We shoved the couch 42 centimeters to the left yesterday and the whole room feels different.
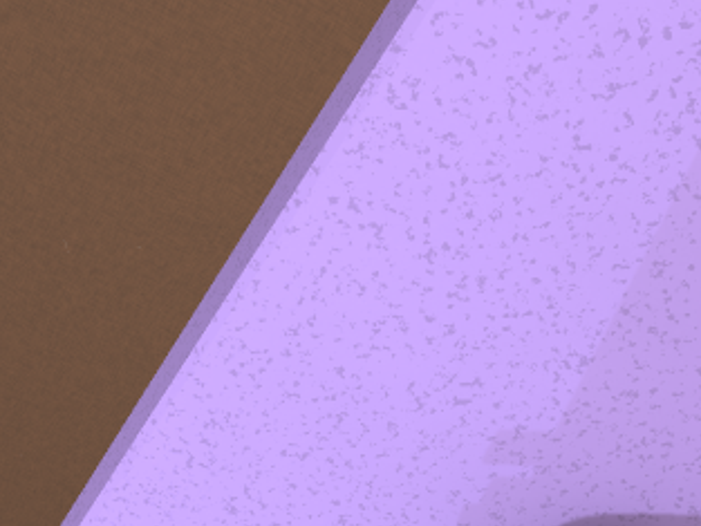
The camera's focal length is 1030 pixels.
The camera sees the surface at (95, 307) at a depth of 118.1 centimeters.
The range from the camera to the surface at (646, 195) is 17.4 centimeters.
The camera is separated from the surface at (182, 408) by 20.9 centimeters.
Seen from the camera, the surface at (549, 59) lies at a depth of 16.2 centimeters.
